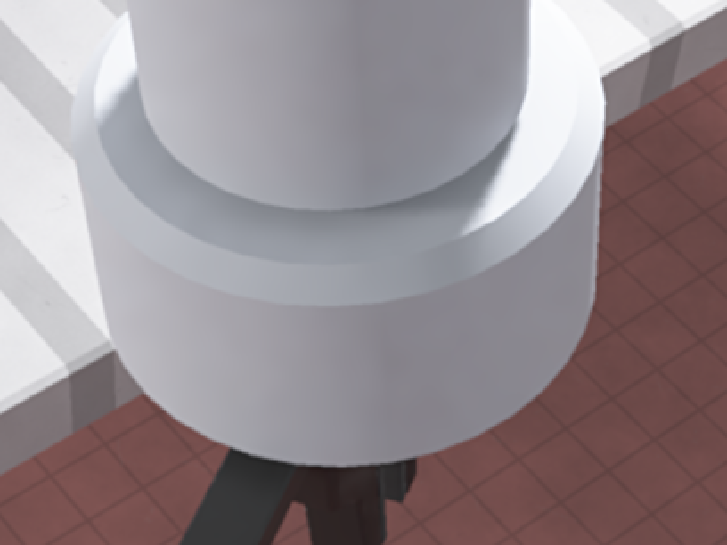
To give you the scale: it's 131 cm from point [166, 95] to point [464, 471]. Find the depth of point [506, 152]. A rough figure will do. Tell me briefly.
29 cm.
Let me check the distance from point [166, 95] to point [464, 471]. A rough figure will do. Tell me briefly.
It comes to 131 cm.
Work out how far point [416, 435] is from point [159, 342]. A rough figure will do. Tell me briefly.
It comes to 4 cm.
